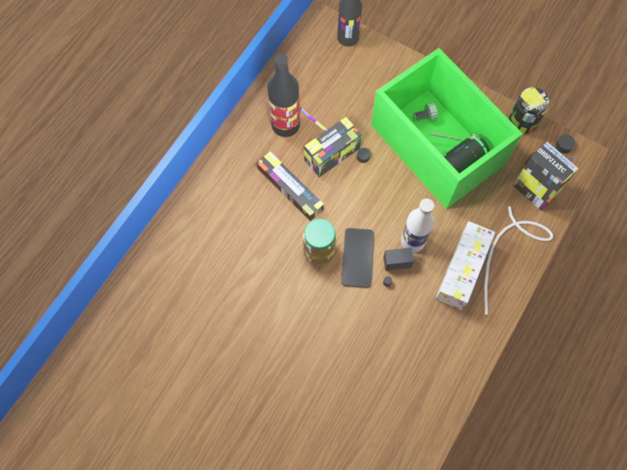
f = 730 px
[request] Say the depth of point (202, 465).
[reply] 1.62 meters
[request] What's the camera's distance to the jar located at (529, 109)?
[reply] 1.8 meters
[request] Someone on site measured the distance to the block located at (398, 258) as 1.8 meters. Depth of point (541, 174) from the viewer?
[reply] 1.78 meters
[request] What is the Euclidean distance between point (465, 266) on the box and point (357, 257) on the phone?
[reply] 0.27 meters
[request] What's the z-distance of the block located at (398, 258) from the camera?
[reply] 1.8 meters
